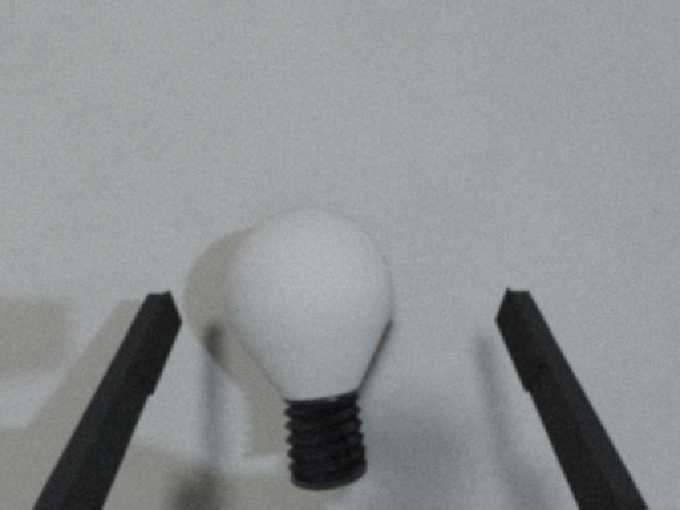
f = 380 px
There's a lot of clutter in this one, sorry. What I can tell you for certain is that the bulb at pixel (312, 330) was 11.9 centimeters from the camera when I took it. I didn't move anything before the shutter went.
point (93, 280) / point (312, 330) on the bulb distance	10.8 centimeters
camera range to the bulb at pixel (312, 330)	11.9 centimeters
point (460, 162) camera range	21.3 centimeters
